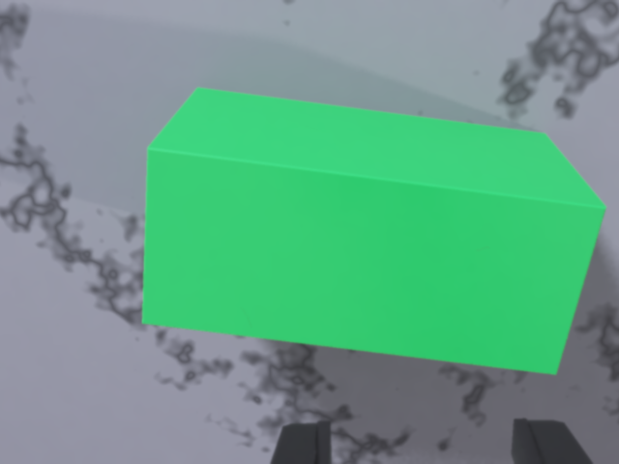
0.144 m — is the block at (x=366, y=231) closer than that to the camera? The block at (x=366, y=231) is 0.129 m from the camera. yes
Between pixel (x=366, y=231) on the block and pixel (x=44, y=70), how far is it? 0.085 m
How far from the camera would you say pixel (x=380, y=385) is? That's 0.195 m.
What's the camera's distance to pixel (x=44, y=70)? Depth: 0.166 m.
